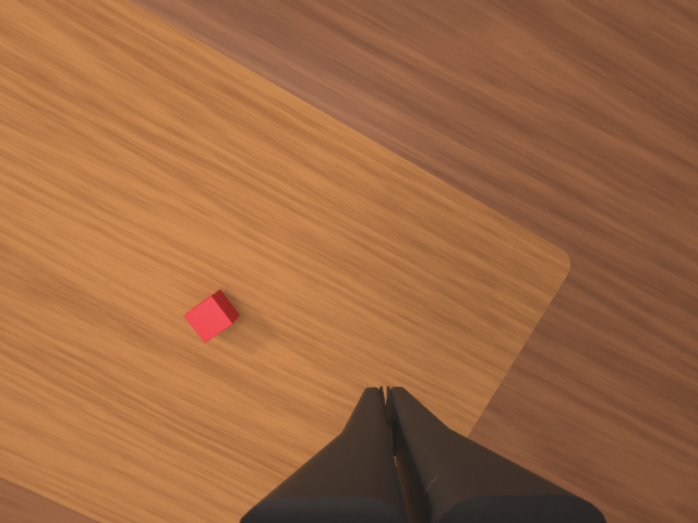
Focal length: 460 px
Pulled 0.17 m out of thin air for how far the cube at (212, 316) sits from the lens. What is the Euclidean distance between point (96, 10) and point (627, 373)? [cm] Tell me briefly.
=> About 45.4 centimetres.
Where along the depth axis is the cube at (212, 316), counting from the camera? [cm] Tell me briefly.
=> About 30.5 centimetres.
